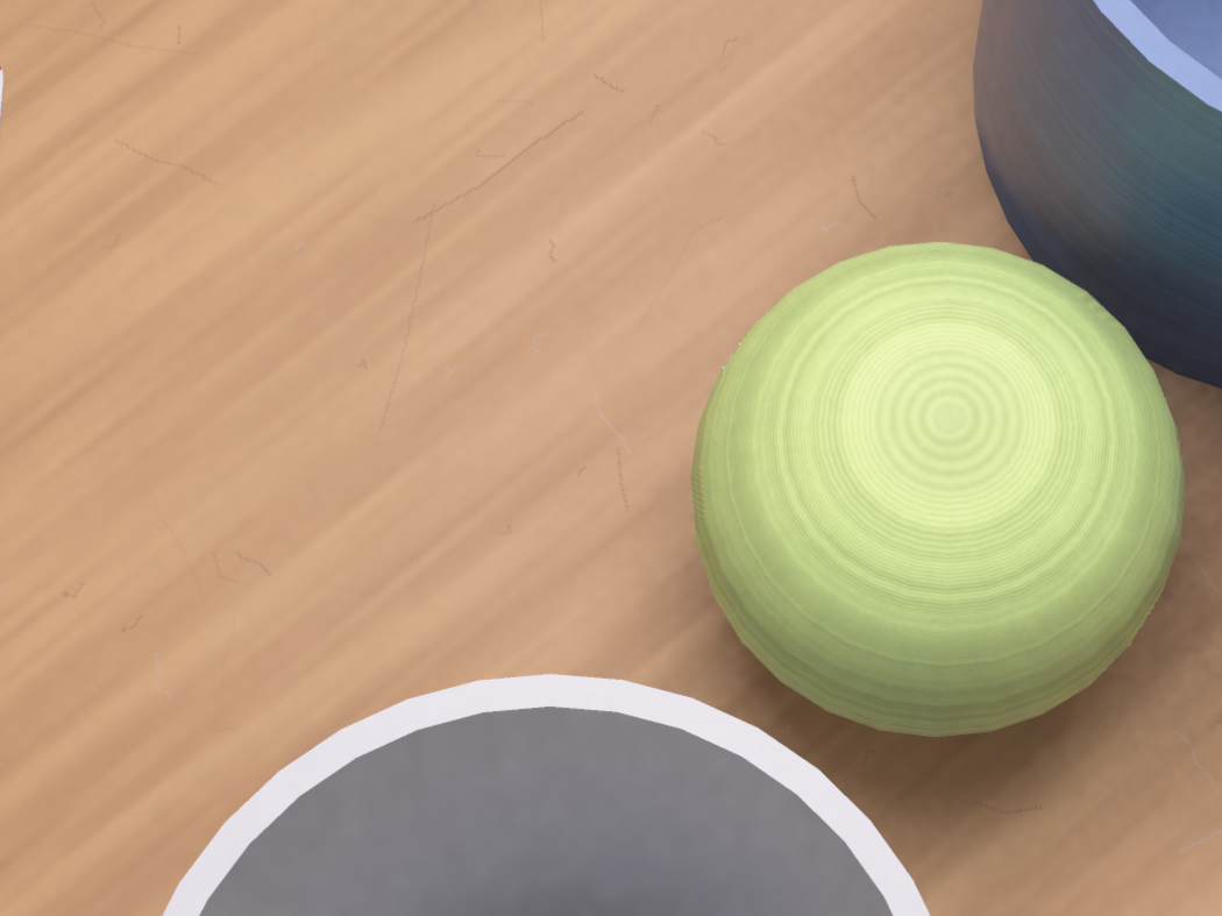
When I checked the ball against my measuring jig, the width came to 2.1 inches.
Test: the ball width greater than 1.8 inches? Yes
